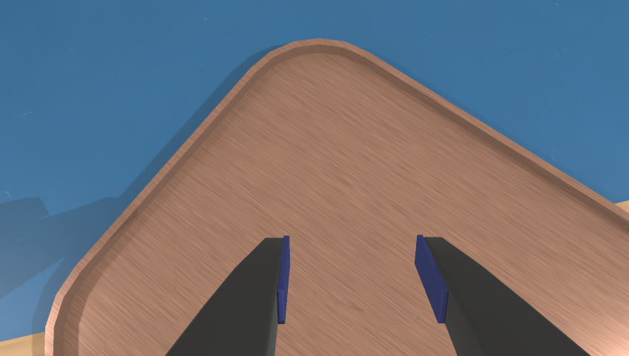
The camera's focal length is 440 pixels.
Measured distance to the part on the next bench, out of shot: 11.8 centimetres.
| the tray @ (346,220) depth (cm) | 23.6 |
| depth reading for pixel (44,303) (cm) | 22.9 |
